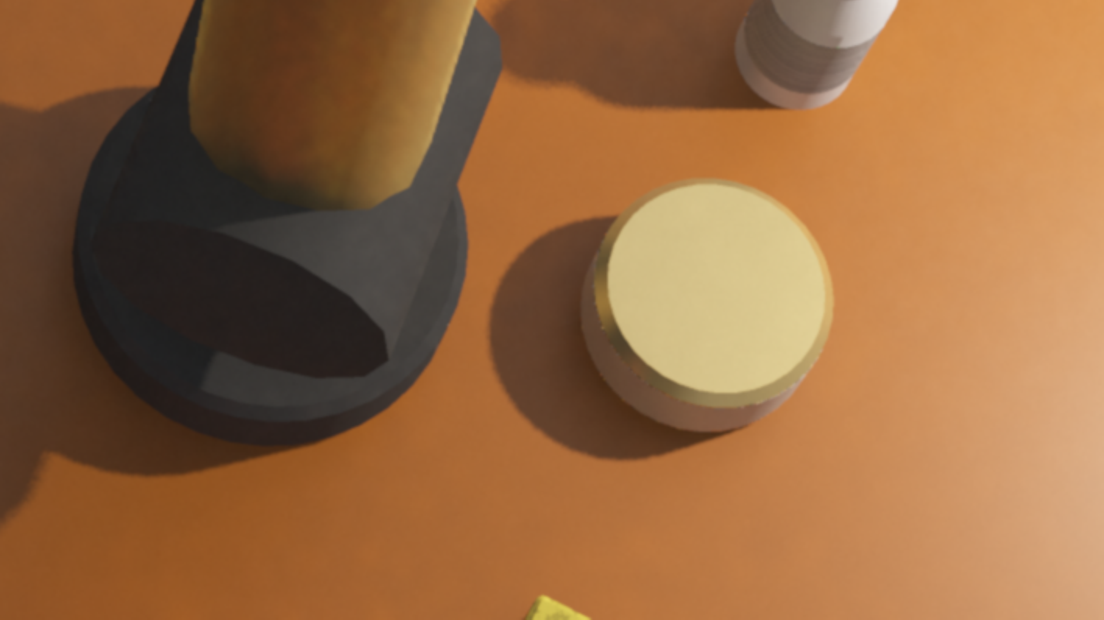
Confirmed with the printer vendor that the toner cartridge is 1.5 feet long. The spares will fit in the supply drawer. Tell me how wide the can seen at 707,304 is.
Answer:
0.3 feet
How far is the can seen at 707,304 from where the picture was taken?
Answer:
4.8 feet
